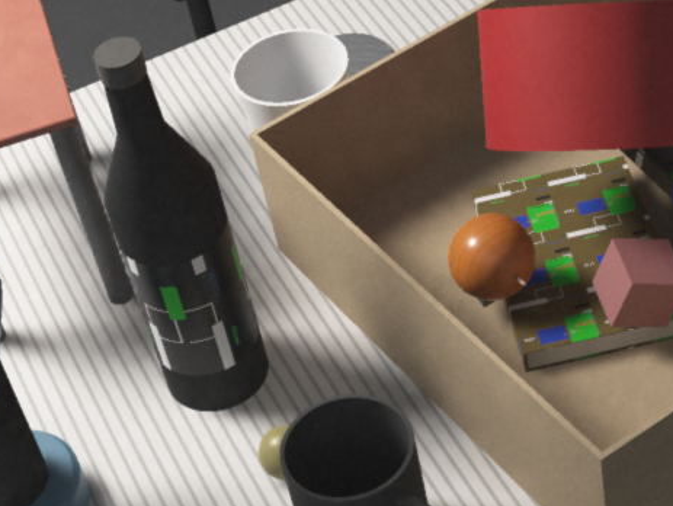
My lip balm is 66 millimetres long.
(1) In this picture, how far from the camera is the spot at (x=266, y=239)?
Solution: The camera sees the spot at (x=266, y=239) at a depth of 1432 millimetres.
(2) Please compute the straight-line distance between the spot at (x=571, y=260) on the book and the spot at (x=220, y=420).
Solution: The straight-line distance between the spot at (x=571, y=260) on the book and the spot at (x=220, y=420) is 280 millimetres.
